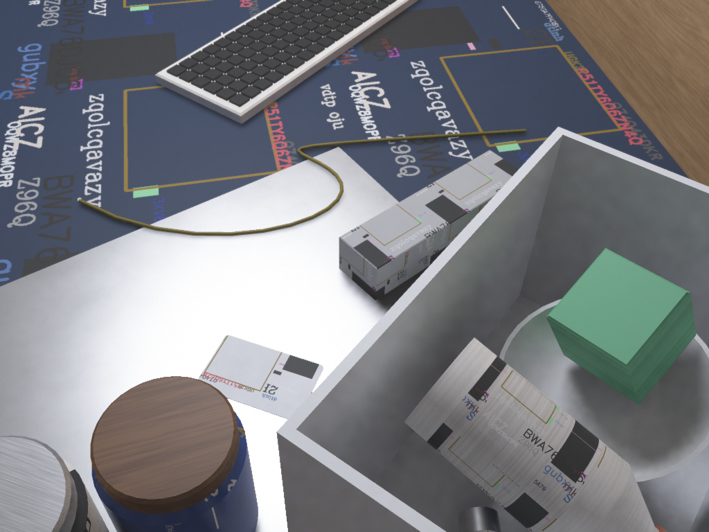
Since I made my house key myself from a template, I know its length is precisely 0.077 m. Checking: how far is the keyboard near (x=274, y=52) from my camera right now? About 0.865 m.
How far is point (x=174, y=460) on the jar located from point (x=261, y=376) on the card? About 0.173 m.
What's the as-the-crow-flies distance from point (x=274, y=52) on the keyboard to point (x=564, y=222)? About 0.454 m.
